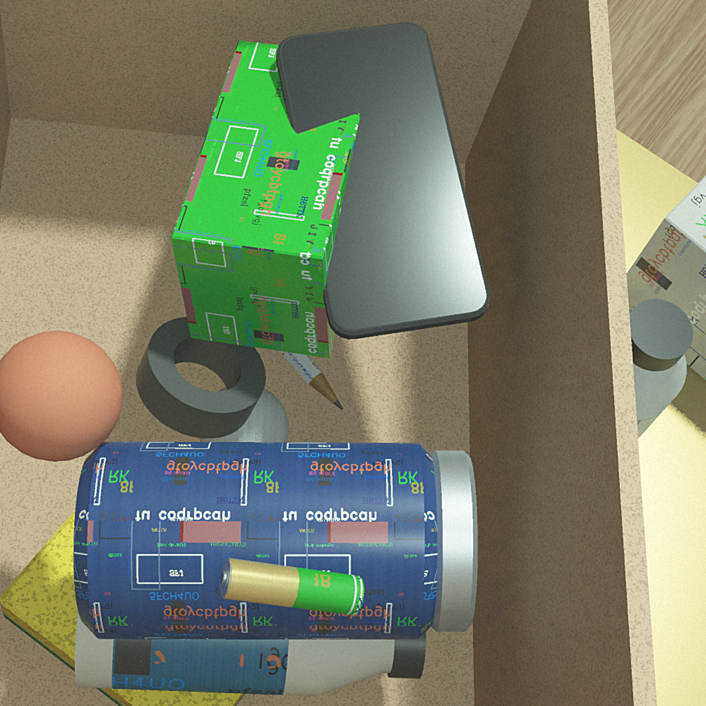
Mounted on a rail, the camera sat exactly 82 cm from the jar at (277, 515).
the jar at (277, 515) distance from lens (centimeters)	82
